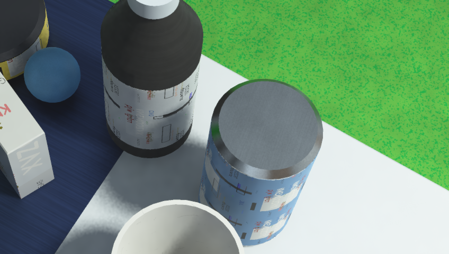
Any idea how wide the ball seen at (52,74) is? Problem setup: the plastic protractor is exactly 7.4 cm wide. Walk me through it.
Distance ≈ 60.2 cm
Opposite edges: (24, 74), (80, 74)
Apparent span = 80 - 24 = 56 px
Focal length ≈ 850 px
Real span = distance * apparent span / focal length = 60.2 * 56 / 850 = 4.0 cm
